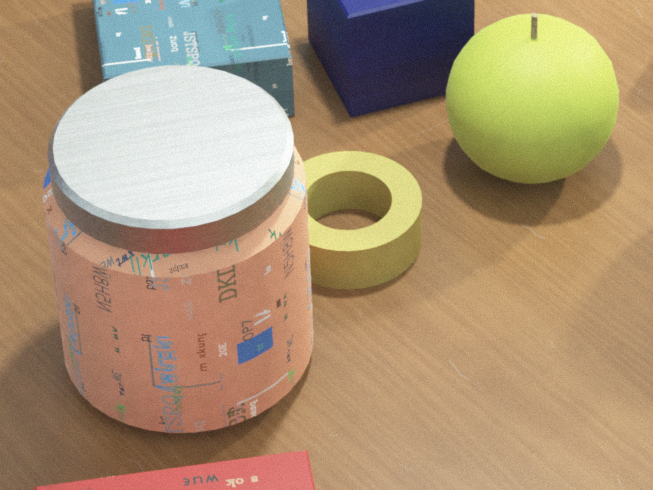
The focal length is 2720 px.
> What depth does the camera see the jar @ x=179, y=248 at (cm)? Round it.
87
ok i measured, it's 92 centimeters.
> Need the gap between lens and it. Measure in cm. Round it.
92
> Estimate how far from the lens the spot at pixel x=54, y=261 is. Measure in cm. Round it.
96
